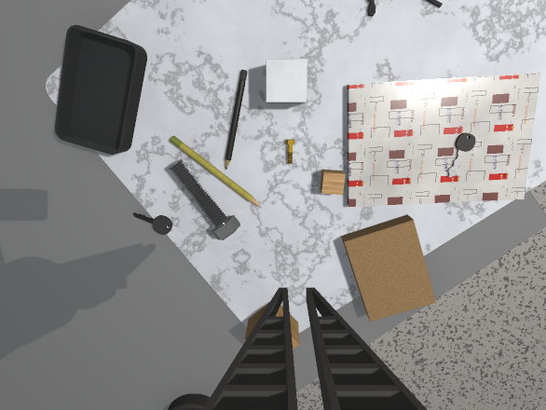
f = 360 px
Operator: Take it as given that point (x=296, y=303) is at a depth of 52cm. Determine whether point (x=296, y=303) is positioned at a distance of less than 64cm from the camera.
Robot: Yes.
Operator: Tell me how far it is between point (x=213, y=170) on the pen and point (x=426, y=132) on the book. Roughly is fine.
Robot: 27cm.
